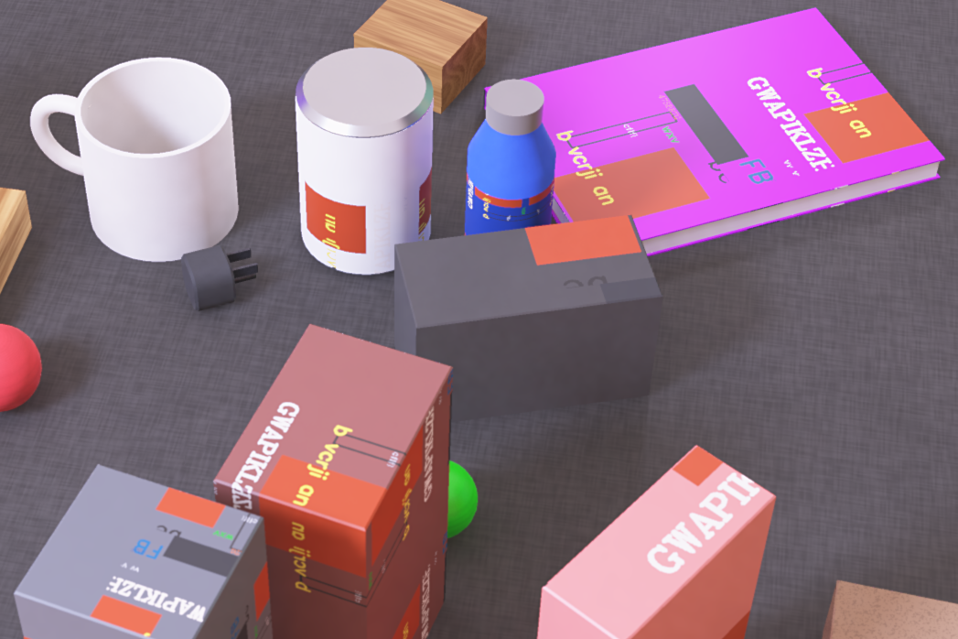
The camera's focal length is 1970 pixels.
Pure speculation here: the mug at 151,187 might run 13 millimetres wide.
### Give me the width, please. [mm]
91 millimetres.

